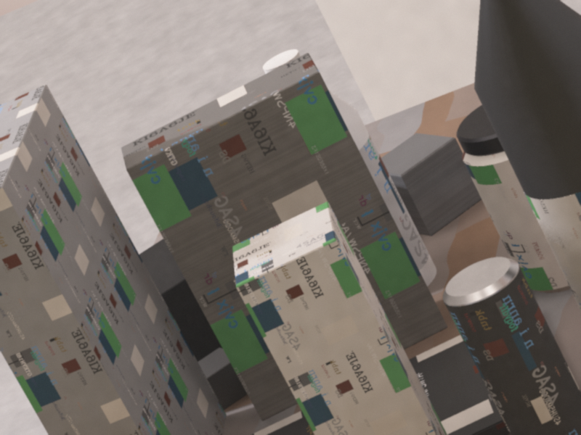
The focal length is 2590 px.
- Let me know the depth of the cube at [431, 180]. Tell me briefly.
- Looks like 2.11 m.
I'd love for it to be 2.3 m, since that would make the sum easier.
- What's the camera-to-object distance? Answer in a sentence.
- It's about 2.11 m away.
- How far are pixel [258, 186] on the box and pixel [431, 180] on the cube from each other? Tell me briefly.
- Approximately 0.26 m.
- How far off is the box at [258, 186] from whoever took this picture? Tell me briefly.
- Roughly 1.88 m from the viewpoint.
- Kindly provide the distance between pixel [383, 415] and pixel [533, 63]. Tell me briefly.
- Roughly 0.24 m in a straight line.
